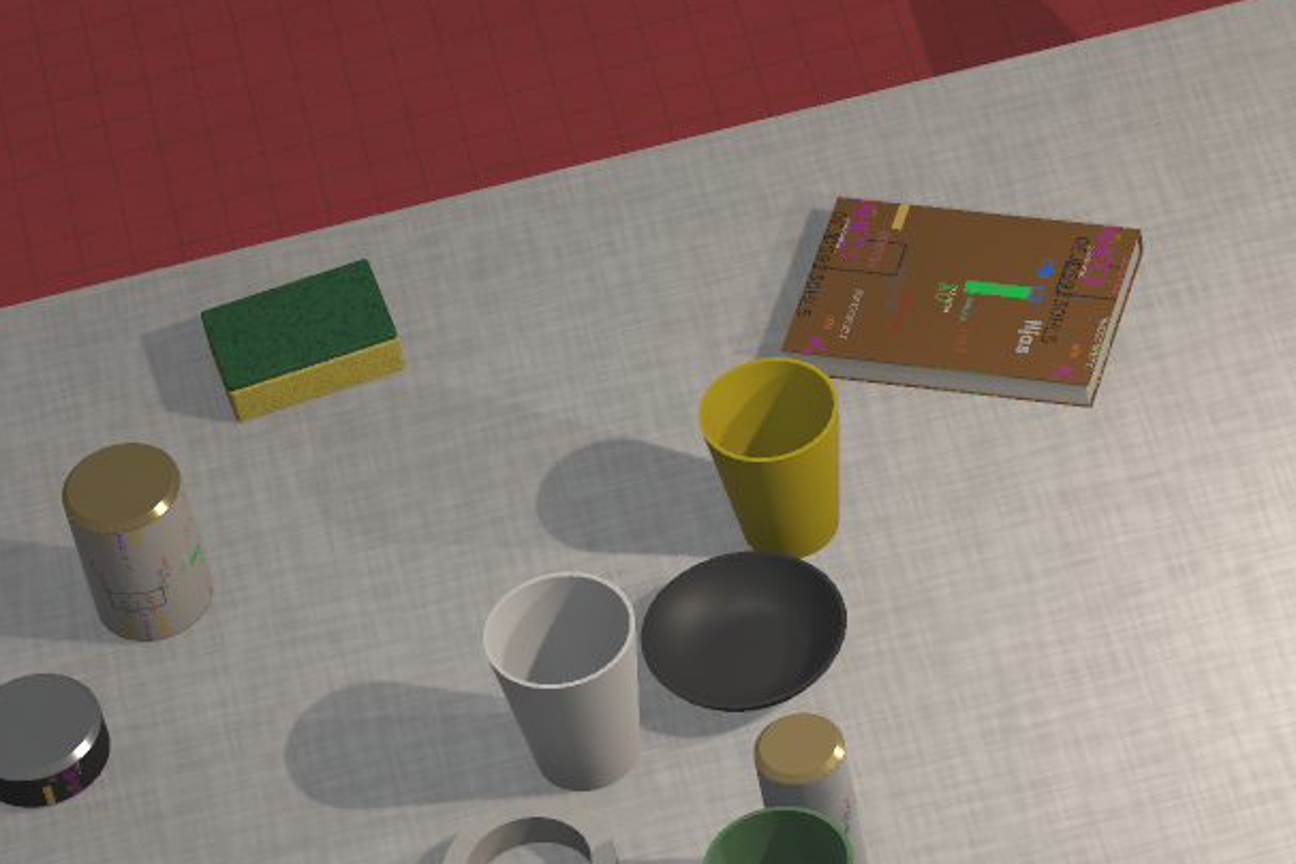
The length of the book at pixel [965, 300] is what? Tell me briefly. 0.2 metres, roughly.
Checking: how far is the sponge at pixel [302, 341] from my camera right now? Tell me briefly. It's 4.25 metres away.
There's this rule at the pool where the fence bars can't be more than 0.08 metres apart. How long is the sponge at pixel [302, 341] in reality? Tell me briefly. Approximately 0.11 metres.
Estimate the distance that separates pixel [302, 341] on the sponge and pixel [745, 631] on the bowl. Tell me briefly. Close to 0.38 metres.
